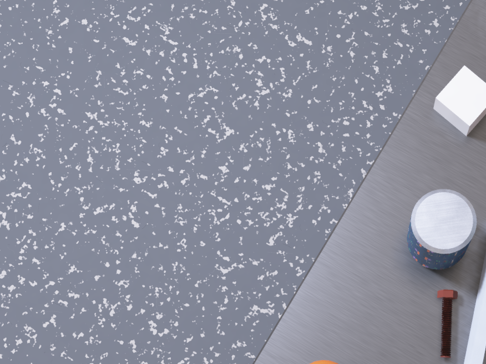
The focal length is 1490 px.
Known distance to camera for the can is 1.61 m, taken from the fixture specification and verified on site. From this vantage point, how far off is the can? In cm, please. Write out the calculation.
Depth = 161.0 cm (your figure)
So the depth is 161.0 cm.
